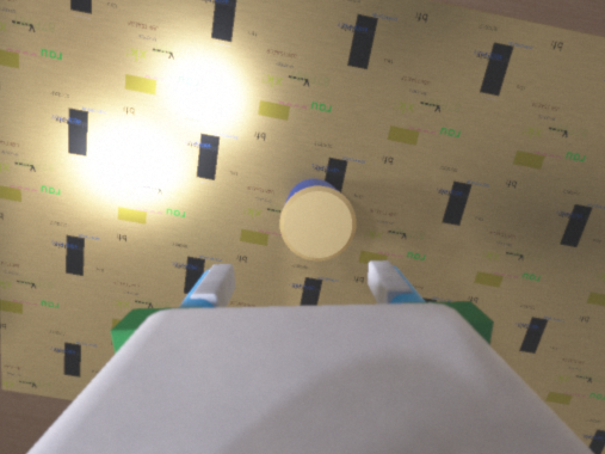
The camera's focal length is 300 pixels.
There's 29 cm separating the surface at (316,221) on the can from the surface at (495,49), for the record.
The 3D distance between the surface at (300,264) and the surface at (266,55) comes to 25 cm.
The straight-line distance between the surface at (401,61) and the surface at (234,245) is 29 cm.
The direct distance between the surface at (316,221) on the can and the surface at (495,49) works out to 29 cm.
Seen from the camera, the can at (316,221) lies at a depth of 25 cm.
